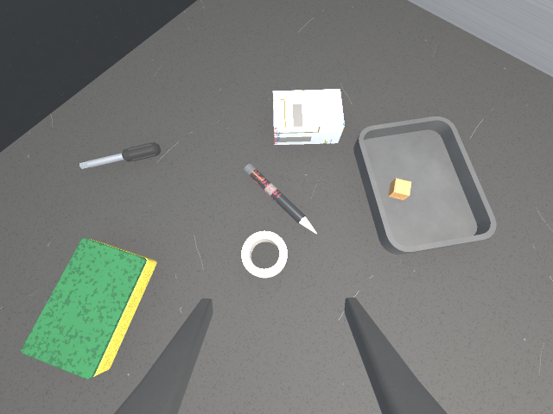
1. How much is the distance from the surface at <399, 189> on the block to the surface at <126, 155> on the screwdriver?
About 327 millimeters
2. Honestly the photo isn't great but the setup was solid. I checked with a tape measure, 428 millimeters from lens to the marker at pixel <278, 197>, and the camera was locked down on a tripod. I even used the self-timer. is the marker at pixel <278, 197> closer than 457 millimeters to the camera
Yes
